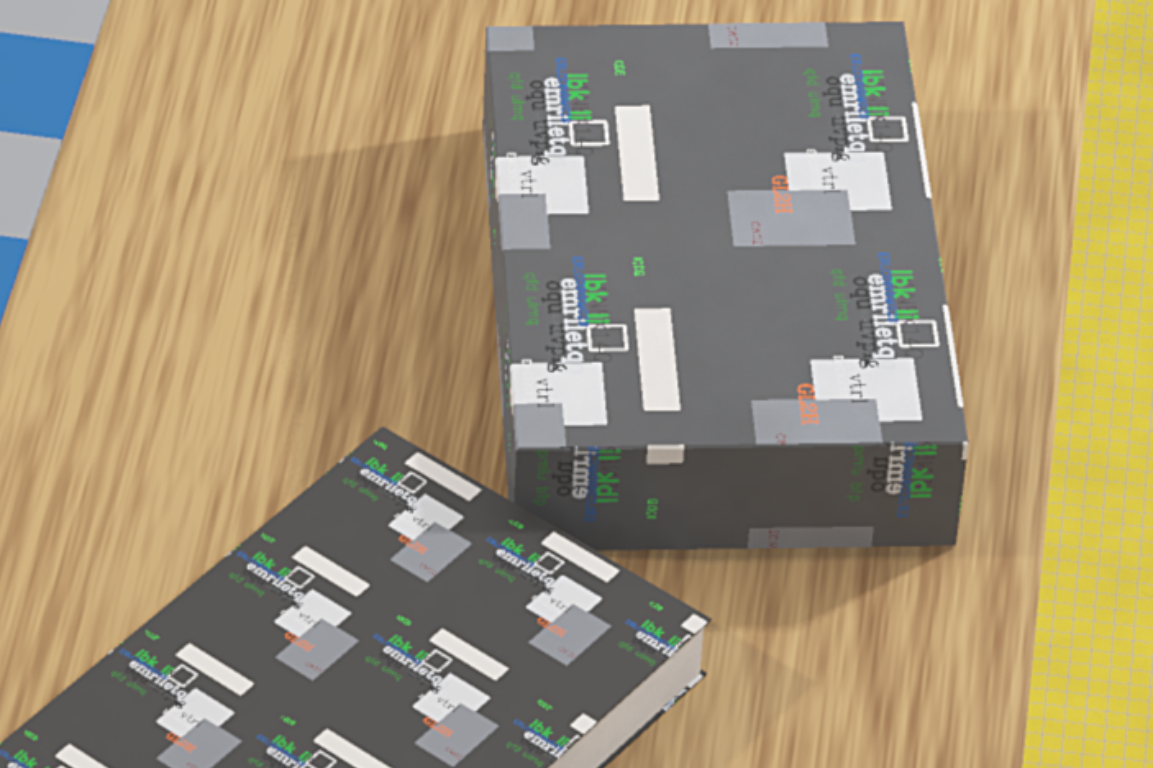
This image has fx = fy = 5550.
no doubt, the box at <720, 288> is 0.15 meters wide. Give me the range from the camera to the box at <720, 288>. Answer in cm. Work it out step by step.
Physical size ≈ 15.0 cm (from the question)
Endpoints: (495, 289), (944, 282)
Size in pixels = sqrt((944 - 495)^2 + (289 - 282)^2) = 449 px
Distance = focal length * physical size / size in pixels = 5550 * 15.0 / 449 = 185.4 cm
